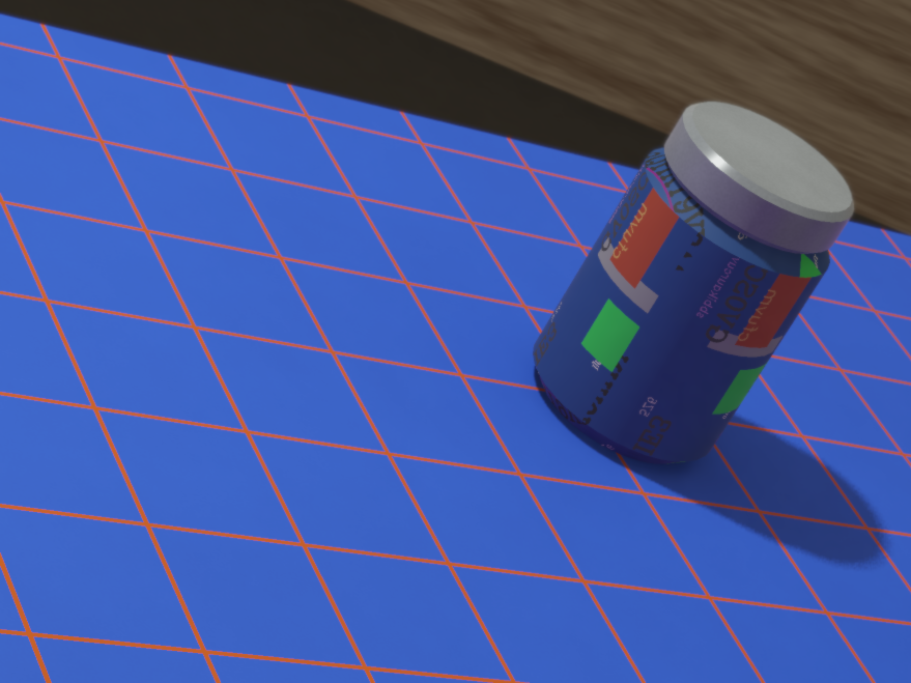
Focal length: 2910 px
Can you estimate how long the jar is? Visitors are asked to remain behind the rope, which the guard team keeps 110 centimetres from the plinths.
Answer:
around 10.7 centimetres
